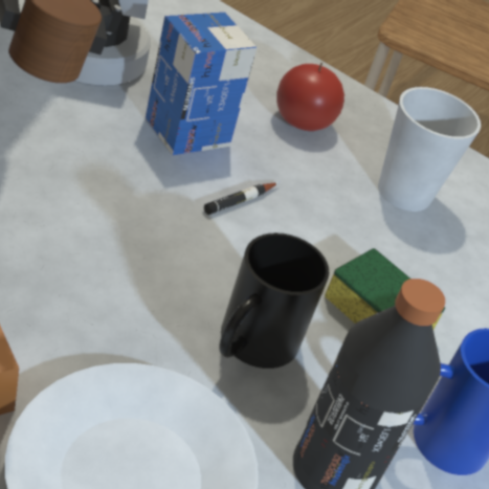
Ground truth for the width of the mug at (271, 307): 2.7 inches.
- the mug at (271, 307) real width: 2.7 inches
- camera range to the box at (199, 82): 35.9 inches
